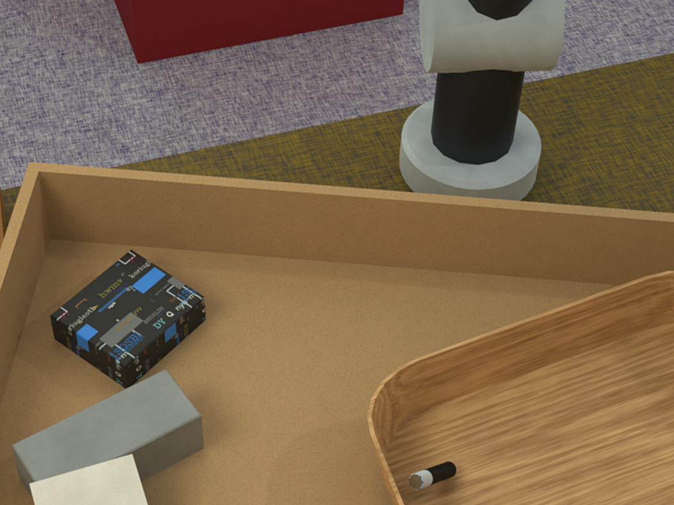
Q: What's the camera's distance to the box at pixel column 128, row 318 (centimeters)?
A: ~97.7 cm
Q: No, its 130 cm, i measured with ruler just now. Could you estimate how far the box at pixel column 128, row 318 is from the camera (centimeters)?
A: 130 cm
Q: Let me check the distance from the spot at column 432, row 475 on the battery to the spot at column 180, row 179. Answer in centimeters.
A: ~38.8 cm
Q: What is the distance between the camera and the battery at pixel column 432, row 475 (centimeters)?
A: ~116.8 cm
